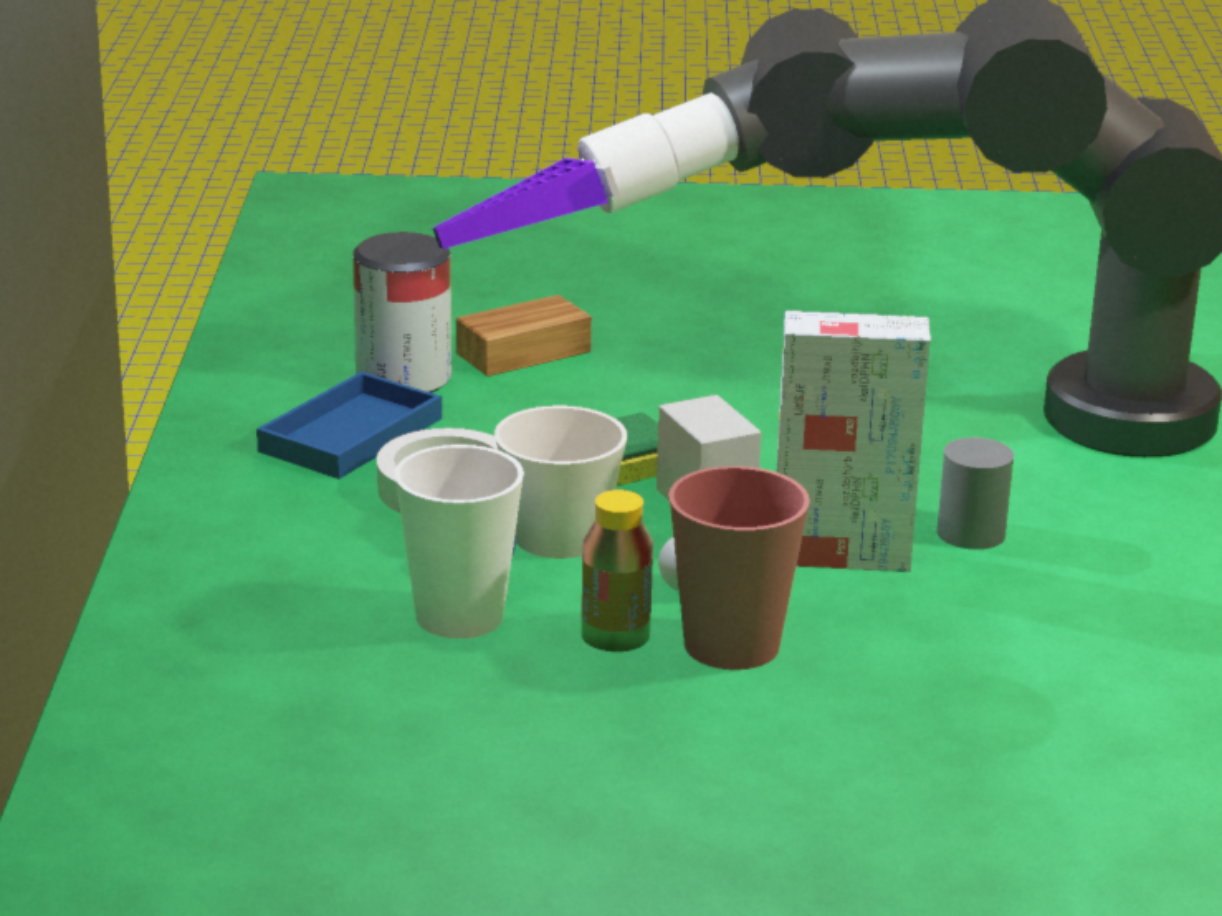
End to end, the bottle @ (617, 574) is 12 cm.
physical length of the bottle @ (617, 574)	12 cm
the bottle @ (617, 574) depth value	198 cm
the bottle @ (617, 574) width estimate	5 cm
